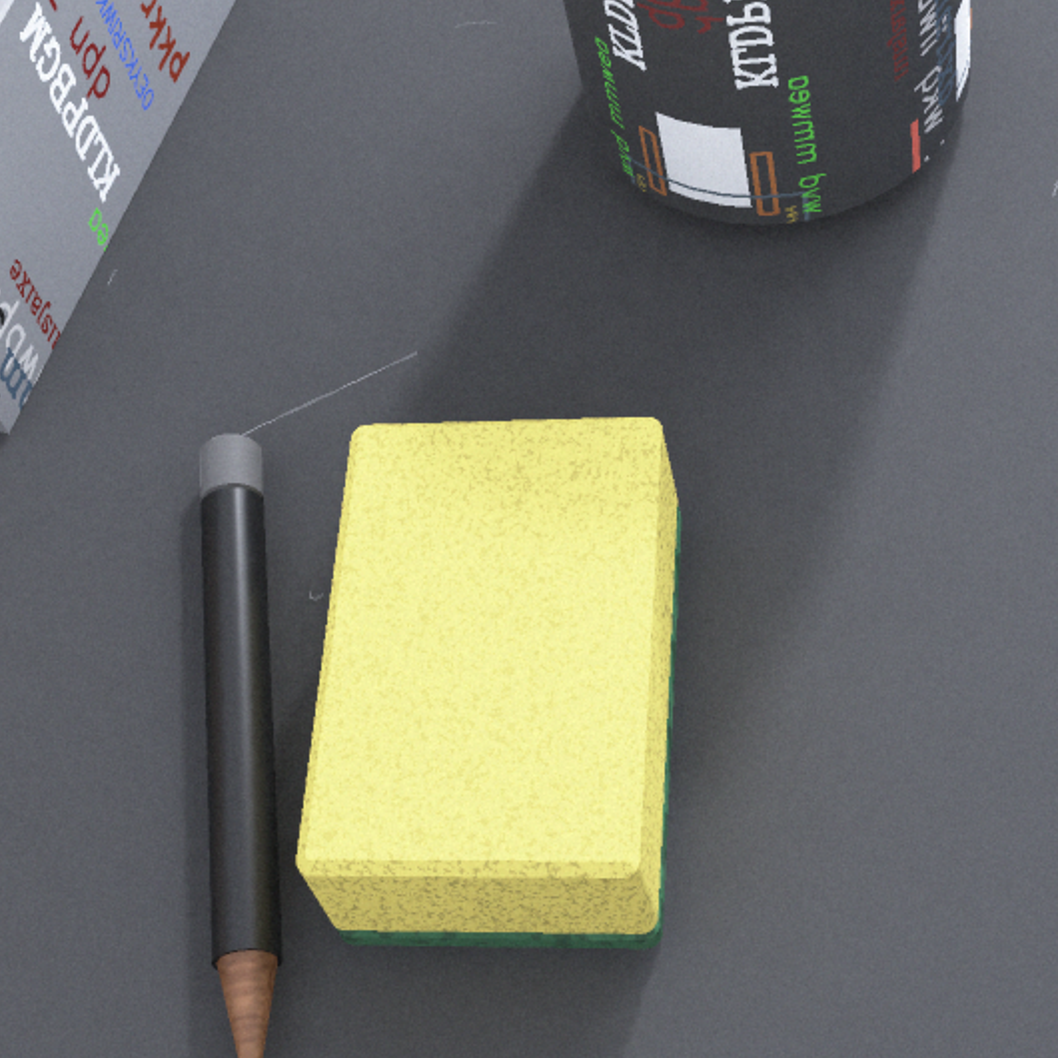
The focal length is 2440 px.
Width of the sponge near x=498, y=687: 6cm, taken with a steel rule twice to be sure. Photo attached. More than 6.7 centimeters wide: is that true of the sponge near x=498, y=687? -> Nope
